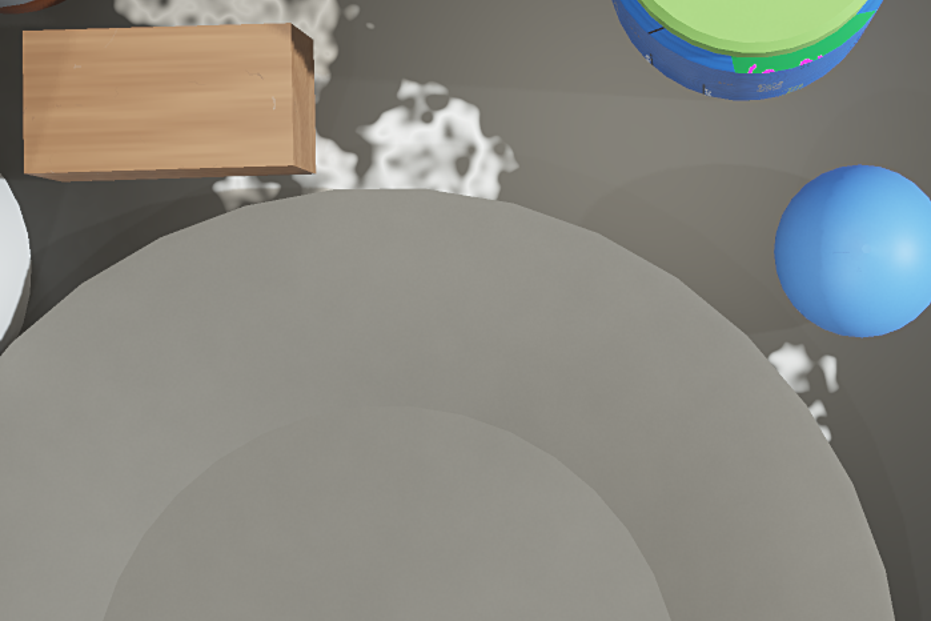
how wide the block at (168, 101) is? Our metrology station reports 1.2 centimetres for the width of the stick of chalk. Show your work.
Depth ≈ 60.3 cm
Edges: (166, 27), (171, 178)
Span in the image = sqrt((171 - 166)^2 + (178 - 27)^2) = 151 px
Focal length ≈ 2470 px
Real span = depth * span in the image / focal length = 60.3 * 151 / 2470 = 3.7 cm
